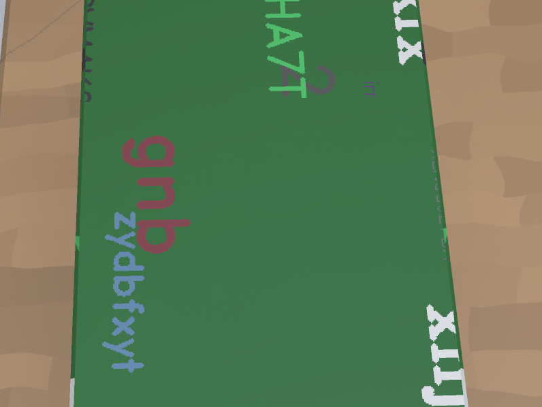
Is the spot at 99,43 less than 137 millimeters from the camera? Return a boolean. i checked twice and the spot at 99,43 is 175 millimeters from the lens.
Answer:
false
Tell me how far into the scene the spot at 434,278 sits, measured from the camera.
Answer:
It's 161 millimeters away.
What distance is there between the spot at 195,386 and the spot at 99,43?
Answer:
Straight line: 67 millimeters.
